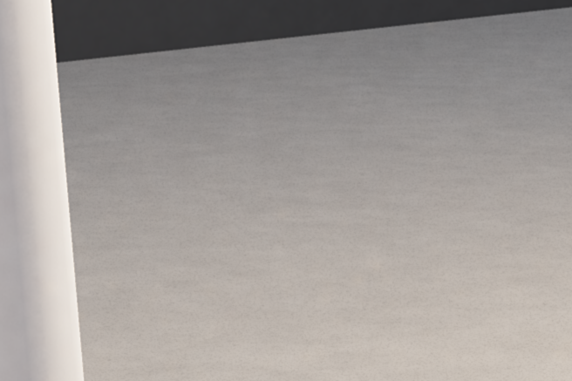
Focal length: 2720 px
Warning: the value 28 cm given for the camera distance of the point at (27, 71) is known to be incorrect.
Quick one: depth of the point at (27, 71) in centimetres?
about 80.2 cm

